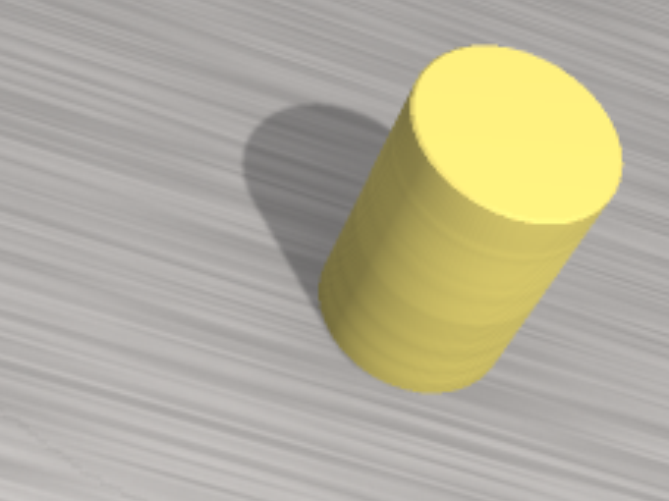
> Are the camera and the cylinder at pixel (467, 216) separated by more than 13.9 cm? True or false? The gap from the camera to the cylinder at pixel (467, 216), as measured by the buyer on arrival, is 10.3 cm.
False
